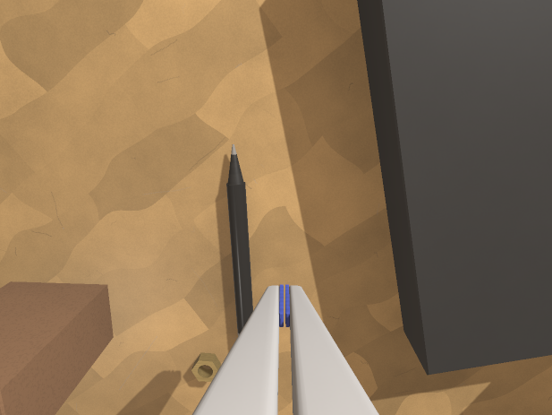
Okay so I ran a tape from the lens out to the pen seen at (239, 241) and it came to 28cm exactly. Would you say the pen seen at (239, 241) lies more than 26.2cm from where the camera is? Yes
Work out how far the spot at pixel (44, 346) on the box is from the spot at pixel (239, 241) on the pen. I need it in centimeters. 14.1cm
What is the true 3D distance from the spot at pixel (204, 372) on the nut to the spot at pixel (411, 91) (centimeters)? 27.9cm
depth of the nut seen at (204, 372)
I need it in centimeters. 32.3cm
